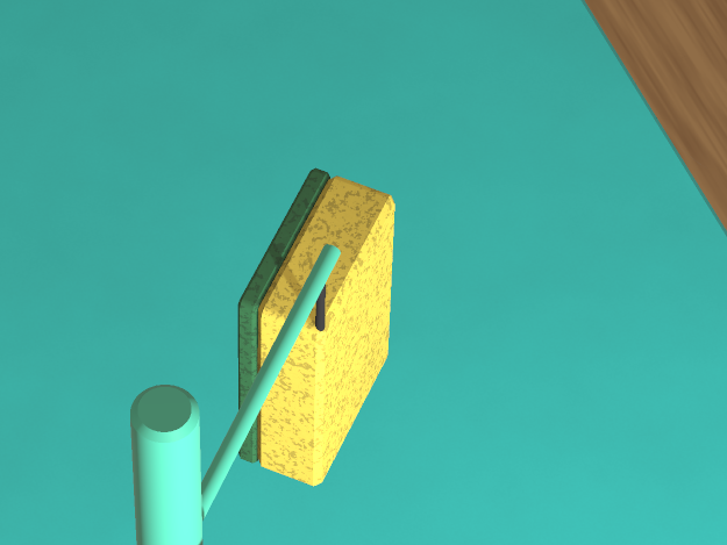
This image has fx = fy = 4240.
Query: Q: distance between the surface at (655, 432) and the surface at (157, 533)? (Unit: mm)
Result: The vector from the surface at (655, 432) to the surface at (157, 533) has a length of 309 mm.
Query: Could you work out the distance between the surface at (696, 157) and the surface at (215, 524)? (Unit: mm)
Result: Taking depth into account, the surface at (696, 157) and the surface at (215, 524) are 884 mm apart.
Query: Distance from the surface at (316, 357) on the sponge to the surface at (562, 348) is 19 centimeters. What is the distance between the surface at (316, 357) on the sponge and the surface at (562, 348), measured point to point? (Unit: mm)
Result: The direct distance between the surface at (316, 357) on the sponge and the surface at (562, 348) works out to 190 mm.
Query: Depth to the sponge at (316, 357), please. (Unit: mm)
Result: Relative to the camera, the sponge at (316, 357) sits at a depth of 1227 mm.
